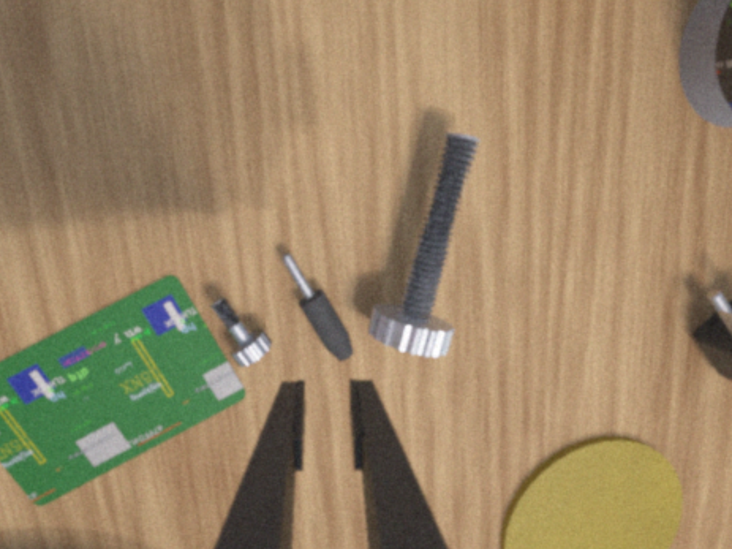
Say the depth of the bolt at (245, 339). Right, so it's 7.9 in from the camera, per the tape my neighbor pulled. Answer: 7.9 in
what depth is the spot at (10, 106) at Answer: approximately 6.7 in
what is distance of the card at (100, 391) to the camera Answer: approximately 7.9 in
